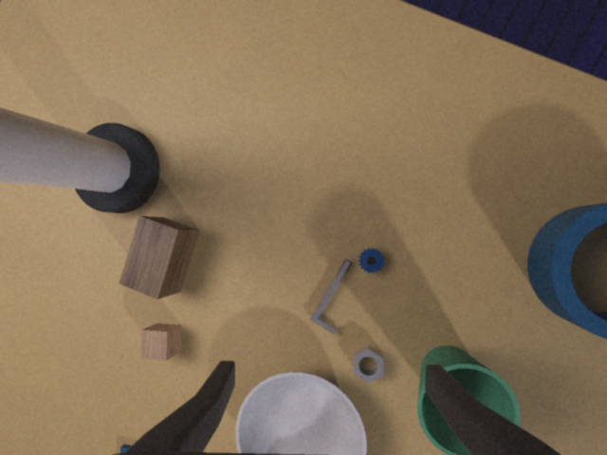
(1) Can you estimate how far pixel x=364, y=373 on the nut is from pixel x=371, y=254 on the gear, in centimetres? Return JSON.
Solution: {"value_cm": 10.5}
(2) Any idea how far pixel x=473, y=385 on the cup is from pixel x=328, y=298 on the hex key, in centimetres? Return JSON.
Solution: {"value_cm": 14.2}
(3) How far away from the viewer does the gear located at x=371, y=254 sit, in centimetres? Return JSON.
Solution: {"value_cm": 34.3}
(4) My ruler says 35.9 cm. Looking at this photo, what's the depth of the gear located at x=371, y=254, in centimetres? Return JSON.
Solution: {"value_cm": 35.9}
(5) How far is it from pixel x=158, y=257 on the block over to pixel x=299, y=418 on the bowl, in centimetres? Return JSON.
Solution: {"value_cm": 20.7}
